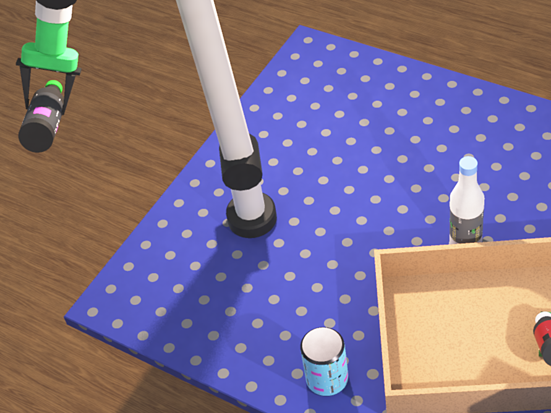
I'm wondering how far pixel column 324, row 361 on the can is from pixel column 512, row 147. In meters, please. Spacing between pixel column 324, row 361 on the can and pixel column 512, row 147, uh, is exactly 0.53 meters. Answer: 0.53 meters.
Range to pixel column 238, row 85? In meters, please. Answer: Roughly 2.67 meters.
